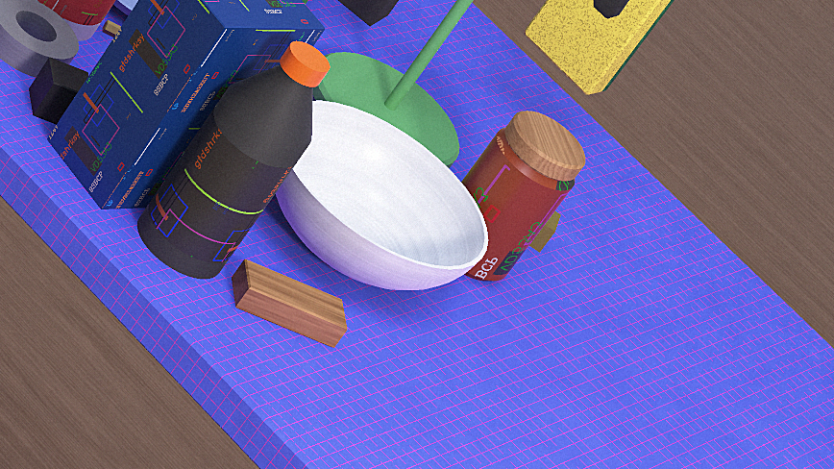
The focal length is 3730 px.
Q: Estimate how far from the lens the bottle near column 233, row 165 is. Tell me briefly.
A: Approximately 2.41 m.
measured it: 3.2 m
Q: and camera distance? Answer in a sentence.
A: That's 3.2 m.
